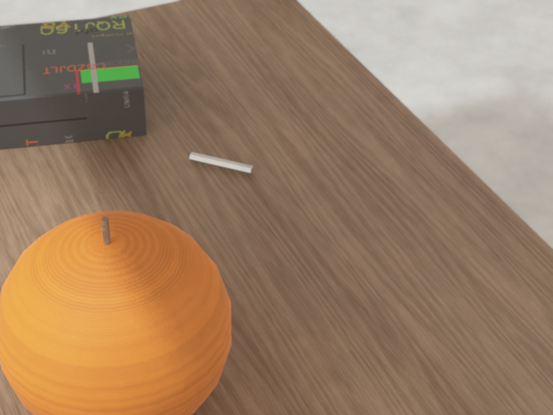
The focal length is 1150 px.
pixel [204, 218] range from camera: 51.2 cm.
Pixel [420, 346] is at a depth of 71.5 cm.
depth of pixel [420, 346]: 71.5 cm.
